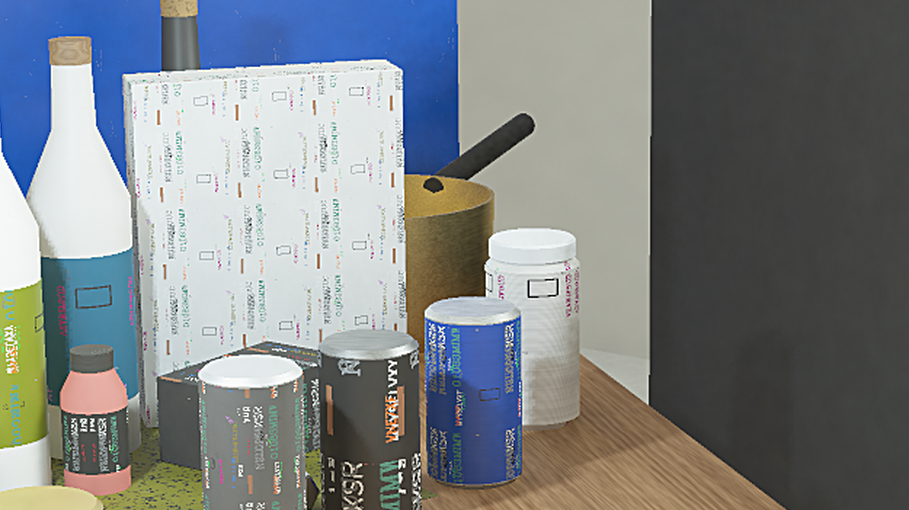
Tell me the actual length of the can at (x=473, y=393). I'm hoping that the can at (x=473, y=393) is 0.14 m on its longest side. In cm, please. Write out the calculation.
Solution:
Depth ≈ 172.6 cm
Edges: (473, 297), (473, 488)
Size in pixels = 488 - 297 = 191 px
Focal length ≈ 2520 px
True size = depth · size in pixels / focal length = 172.6 · 191 / 2520 = 13.1 cm
